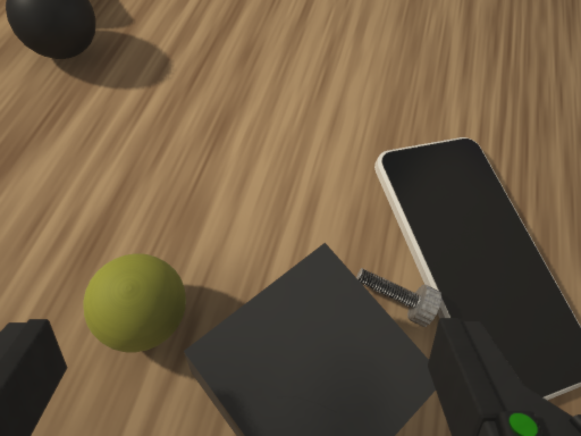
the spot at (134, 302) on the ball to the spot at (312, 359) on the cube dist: 6.9 centimetres
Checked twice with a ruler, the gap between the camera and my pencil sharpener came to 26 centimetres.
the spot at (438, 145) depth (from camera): 25.7 centimetres
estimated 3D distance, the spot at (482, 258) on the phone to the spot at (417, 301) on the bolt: 5 centimetres
